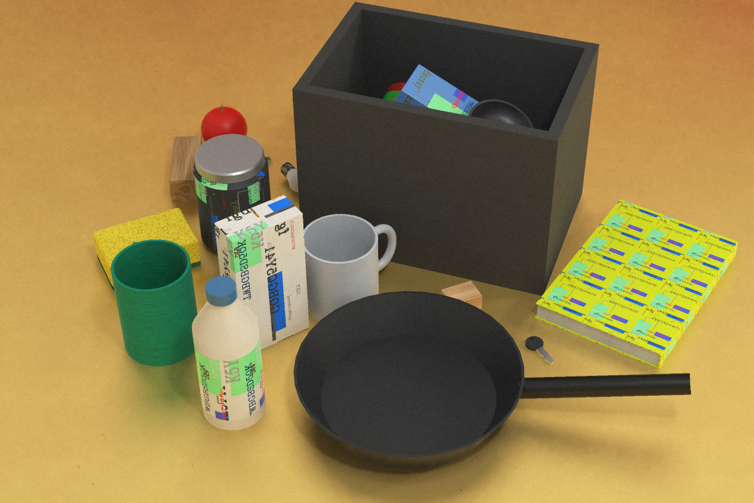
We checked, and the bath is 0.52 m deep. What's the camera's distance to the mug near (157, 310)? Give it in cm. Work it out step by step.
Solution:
Actual span ≈ 8.2 cm
Endpoints: (117, 309), (194, 296)
Apparent span = sqrt((194 - 117)^2 + (309 - 296)^2) = 78 px
Focal length ≈ 1330 px
Distance from the camera = focal length * actual span / apparent span = 1330 * 8.2 / 78 = 139.8 cm
